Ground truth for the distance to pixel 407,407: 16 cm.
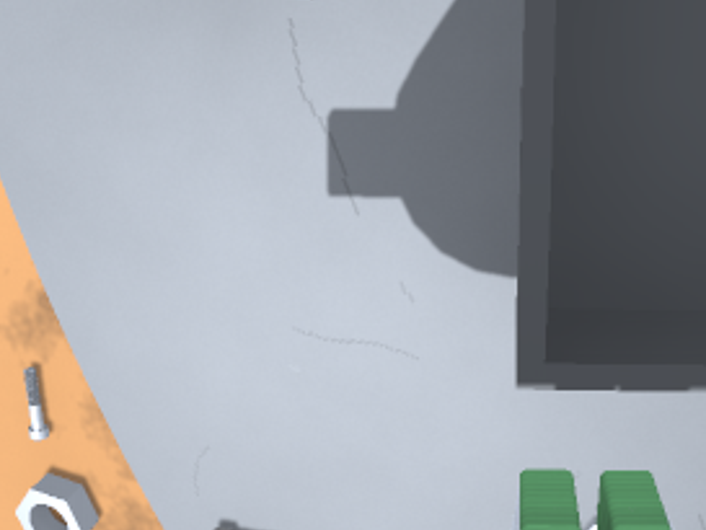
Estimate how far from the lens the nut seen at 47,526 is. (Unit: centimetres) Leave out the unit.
18
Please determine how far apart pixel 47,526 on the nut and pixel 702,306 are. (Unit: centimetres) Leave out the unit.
15
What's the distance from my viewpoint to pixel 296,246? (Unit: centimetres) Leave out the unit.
16
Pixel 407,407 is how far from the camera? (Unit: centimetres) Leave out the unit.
16
